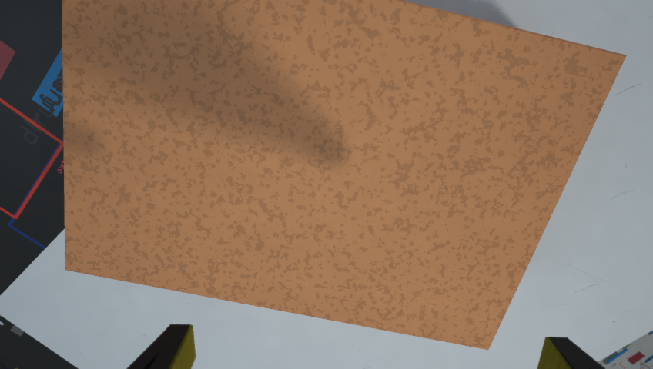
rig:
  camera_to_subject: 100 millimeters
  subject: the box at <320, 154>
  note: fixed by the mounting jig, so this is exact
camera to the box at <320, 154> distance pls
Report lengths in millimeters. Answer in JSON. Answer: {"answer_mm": 100}
